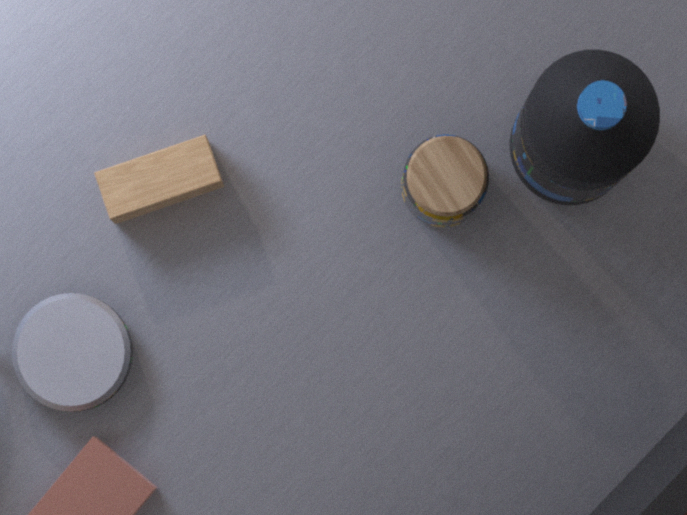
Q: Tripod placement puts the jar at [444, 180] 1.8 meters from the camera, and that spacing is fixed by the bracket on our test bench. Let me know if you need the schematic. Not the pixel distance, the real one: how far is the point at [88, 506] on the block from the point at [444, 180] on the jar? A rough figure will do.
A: 0.3 meters
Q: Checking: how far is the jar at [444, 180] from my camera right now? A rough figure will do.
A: 1.8 meters
